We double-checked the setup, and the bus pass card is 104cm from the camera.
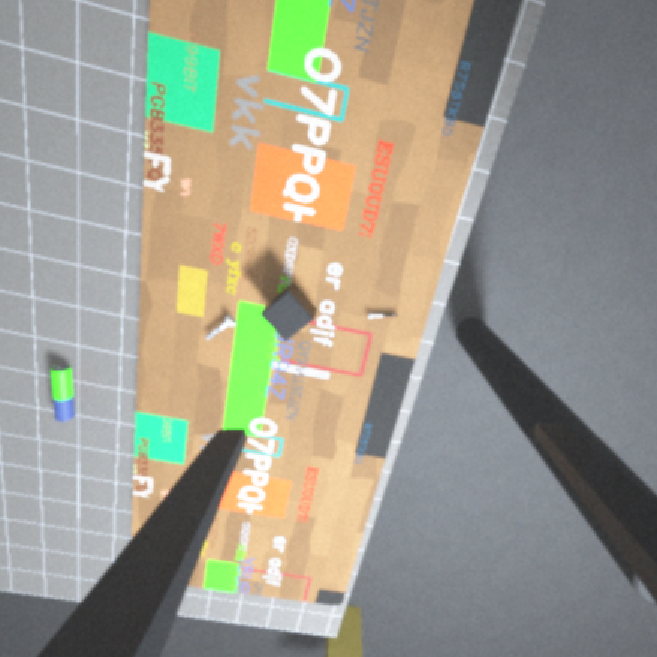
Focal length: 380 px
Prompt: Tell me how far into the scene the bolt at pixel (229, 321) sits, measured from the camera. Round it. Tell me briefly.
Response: About 32cm from the camera.

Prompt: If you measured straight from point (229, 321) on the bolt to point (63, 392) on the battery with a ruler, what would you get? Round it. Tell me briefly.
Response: Estimated: 16cm.

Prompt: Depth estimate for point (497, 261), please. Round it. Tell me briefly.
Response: Depth: 100cm.

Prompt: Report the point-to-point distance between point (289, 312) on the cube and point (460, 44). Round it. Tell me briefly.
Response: Somewhere around 22cm.

